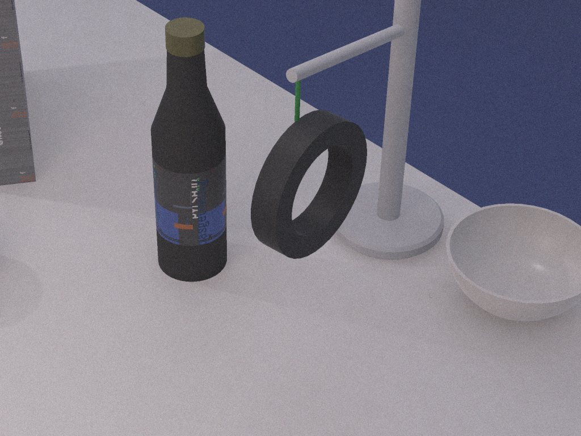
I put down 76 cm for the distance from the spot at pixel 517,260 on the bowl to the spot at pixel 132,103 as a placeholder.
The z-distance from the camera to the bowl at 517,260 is 109.3 cm.
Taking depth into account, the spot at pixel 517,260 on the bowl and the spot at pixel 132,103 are 43.5 cm apart.
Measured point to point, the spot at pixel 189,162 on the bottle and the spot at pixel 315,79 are 179 cm apart.
